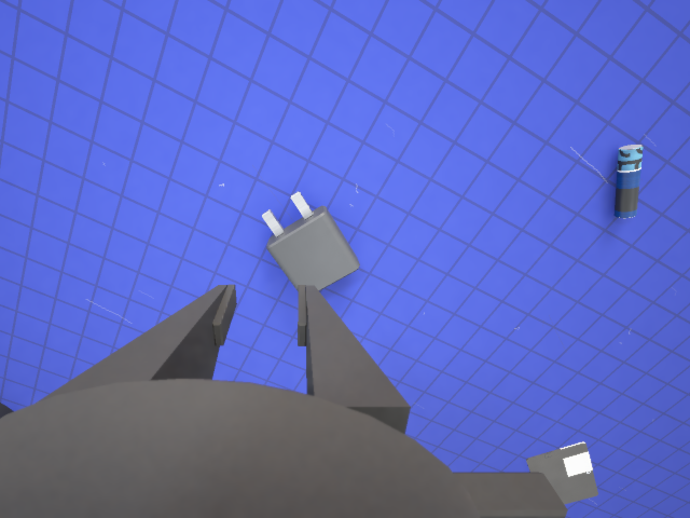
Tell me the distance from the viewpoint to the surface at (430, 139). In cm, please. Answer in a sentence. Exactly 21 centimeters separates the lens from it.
No need to estimate: it's 21cm.
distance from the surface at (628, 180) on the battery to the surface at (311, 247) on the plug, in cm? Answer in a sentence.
It comes to 19.9cm.
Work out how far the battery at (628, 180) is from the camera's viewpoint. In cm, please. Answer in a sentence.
That's 22.6cm.
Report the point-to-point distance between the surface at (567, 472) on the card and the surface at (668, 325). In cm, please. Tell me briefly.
Straight line: 17.1cm.
